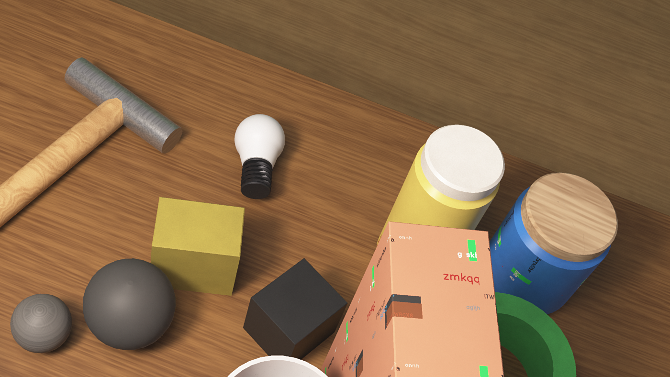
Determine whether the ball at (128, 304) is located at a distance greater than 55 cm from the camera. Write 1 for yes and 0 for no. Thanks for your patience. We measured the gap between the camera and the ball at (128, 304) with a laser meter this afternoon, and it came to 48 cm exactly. 0
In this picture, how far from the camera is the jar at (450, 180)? 48 cm
